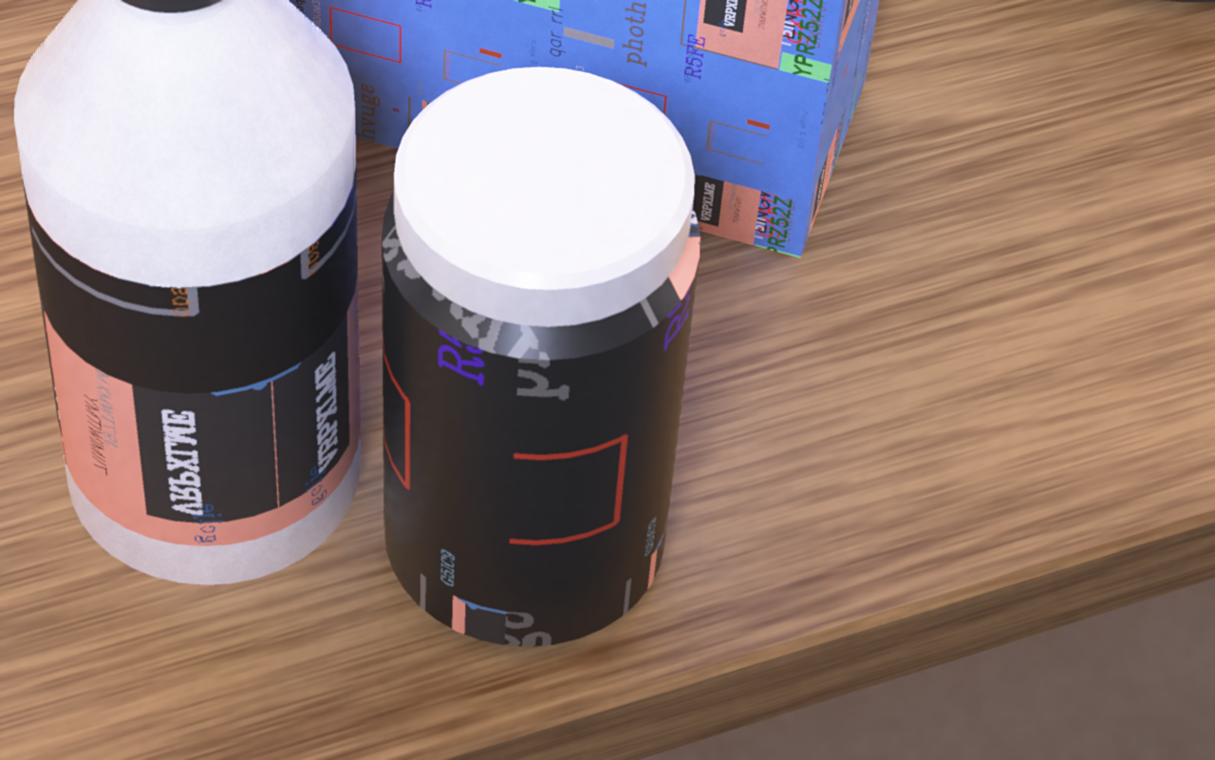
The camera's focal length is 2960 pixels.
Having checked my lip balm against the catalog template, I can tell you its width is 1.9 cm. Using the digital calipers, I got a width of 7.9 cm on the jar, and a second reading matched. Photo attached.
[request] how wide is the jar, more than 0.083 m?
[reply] Nope
